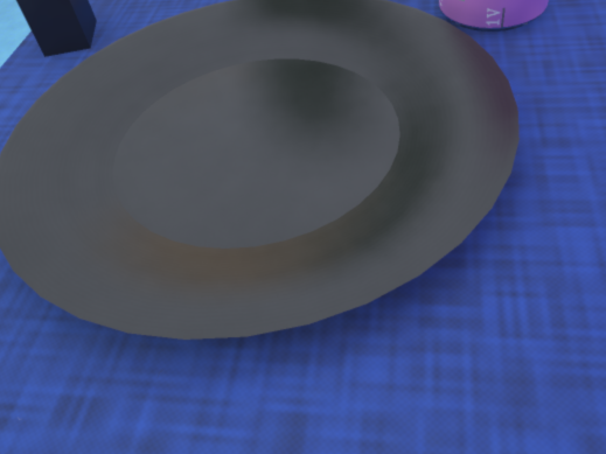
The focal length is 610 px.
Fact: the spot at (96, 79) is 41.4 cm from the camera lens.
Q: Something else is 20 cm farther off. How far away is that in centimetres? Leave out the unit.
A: 61.4
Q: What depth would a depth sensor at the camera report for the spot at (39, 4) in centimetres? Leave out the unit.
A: 44.9
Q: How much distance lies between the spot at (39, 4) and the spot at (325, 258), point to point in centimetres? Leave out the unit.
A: 31.8
